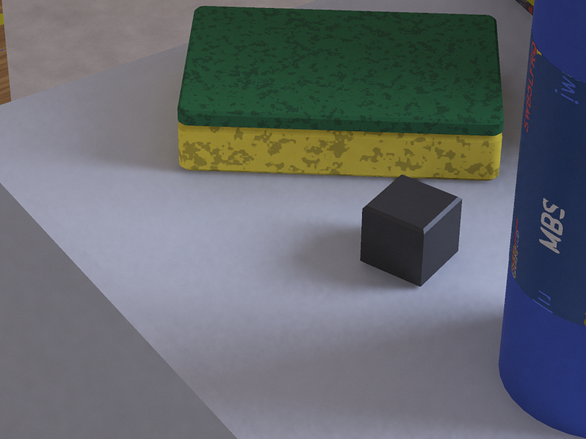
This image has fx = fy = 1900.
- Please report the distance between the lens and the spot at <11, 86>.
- 295.1 cm.
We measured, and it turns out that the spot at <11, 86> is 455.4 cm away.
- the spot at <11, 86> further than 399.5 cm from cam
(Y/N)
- Y.
